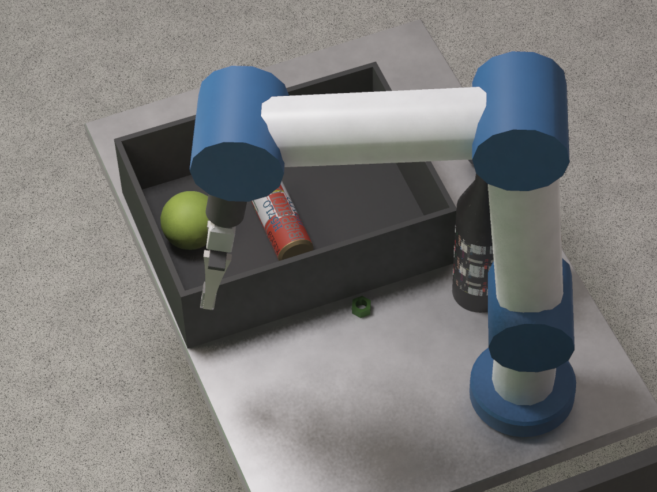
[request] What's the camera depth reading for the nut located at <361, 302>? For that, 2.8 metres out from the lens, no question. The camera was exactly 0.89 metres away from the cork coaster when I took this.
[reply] The stated value is 2.8 metres.
